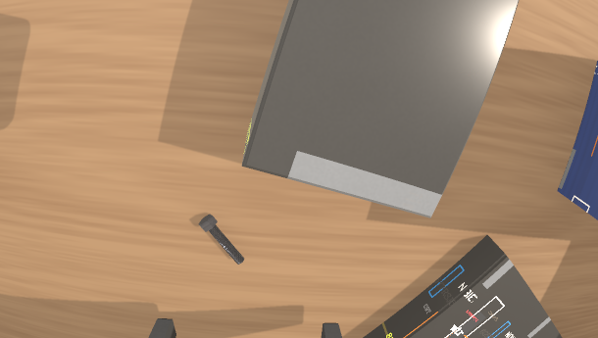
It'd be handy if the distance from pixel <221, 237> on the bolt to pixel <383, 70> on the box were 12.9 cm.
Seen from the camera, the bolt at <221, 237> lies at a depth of 10.4 cm.
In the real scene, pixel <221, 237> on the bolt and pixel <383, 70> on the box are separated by 6.7 cm, point to point.
